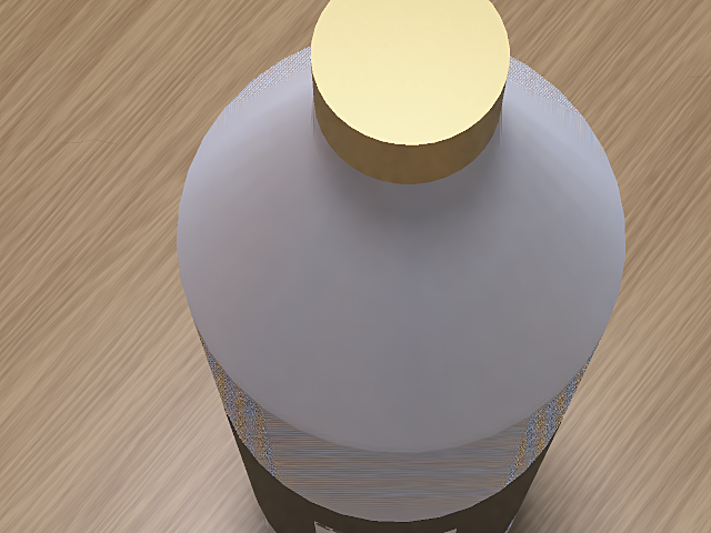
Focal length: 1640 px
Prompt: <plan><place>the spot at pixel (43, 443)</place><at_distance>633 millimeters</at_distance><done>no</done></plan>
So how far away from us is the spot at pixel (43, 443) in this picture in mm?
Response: 545 millimeters

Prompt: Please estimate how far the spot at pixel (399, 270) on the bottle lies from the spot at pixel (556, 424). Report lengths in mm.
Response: 101 millimeters

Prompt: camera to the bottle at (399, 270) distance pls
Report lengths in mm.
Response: 275 millimeters

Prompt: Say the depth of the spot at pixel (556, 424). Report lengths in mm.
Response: 363 millimeters

